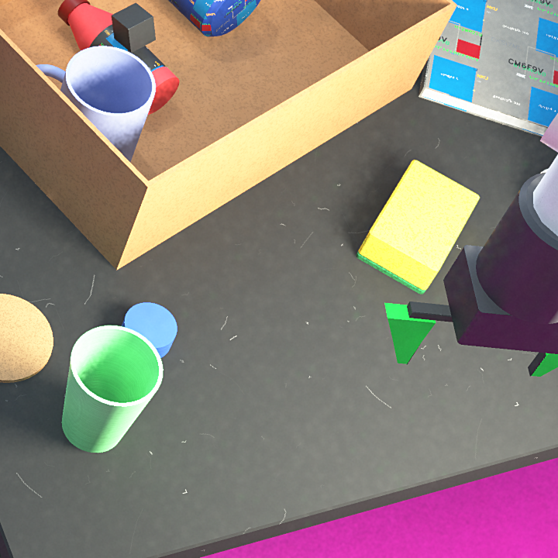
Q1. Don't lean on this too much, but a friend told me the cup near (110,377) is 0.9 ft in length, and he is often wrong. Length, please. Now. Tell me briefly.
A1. Around 0.3 ft long.

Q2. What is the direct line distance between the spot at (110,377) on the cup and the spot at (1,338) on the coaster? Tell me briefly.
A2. Around 0.3 ft, point to point.

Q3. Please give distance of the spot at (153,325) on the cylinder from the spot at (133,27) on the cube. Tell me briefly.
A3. Around 0.9 ft.

